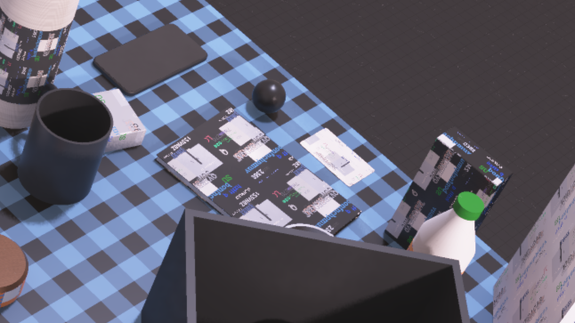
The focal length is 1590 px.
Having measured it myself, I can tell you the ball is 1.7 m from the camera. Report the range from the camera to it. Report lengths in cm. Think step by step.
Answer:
Distance from the camera ≈ 170.0 cm, as given
No estimate is needed, so the answer is 170.0 cm.
